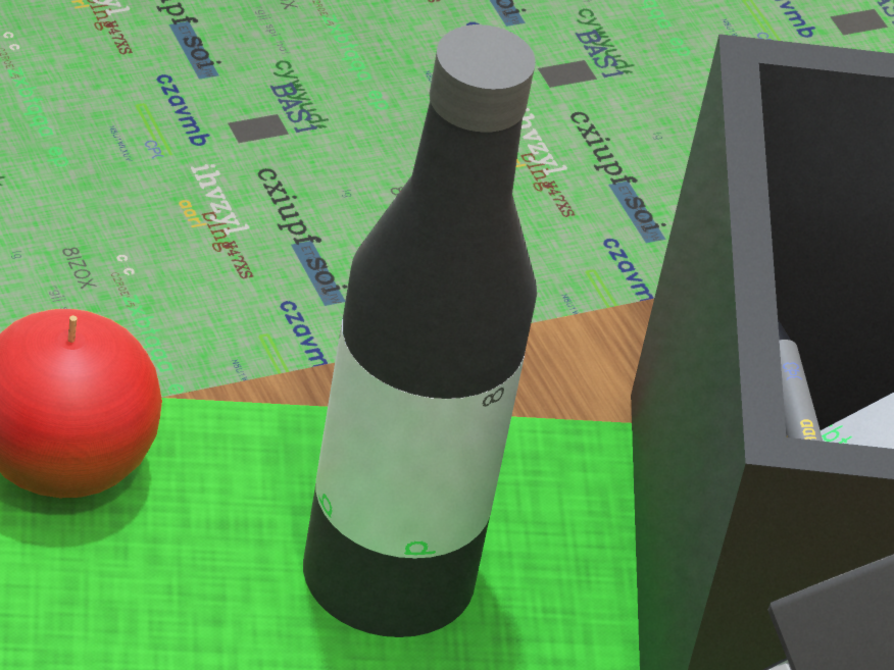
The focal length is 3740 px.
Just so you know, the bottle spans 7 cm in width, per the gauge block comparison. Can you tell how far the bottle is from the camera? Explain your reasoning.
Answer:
Real size ≈ 7.0 cm (your figure)
Opposite edges: (344, 312), (525, 348)
Size in pixels = √((525 - 344)² + (348 - 312)²) = 185 px
Depth = focal length × real size / size in pixels = 3740 × 7.0 / 185 = 141.5 cm
